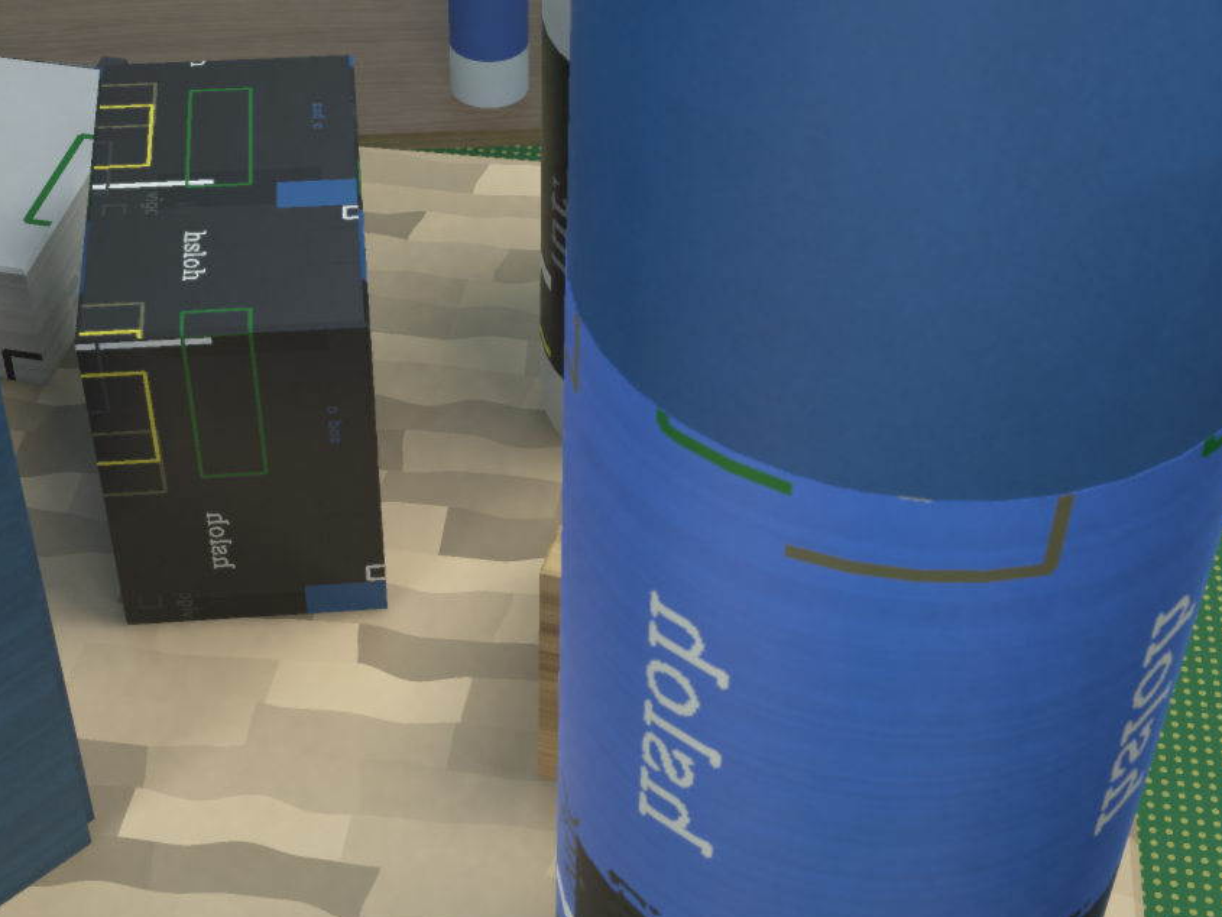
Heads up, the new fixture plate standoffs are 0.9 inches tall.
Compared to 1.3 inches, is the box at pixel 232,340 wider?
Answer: Yep.
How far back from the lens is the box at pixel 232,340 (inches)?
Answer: About 14 inches.
